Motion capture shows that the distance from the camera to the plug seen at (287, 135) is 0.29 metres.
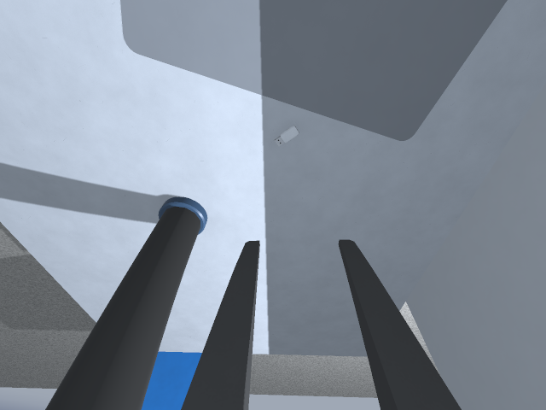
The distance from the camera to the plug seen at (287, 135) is 0.29 metres.
